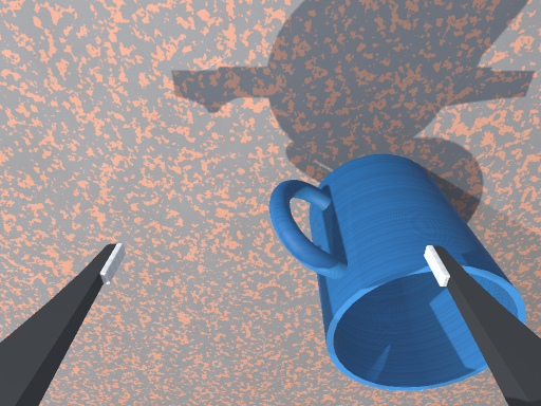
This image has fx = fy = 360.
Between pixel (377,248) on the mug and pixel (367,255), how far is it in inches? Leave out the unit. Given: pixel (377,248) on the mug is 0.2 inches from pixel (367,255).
0.2
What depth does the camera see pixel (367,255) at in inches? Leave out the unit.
6
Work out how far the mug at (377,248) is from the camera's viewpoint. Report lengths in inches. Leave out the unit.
6
